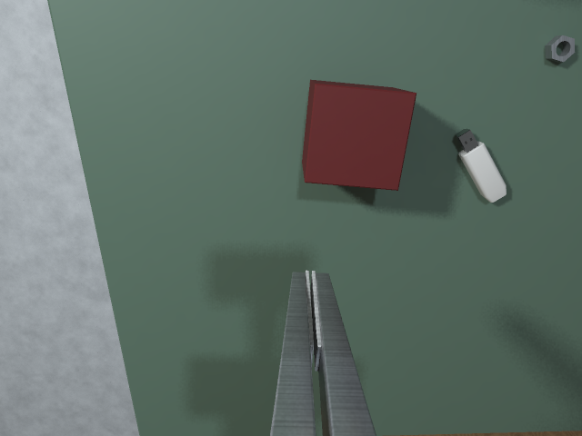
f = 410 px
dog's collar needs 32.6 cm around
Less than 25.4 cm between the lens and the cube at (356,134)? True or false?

true

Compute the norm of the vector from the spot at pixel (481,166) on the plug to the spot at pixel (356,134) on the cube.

9.8 cm

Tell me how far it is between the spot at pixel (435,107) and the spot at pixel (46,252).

134.7 cm

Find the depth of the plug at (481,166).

25.6 cm

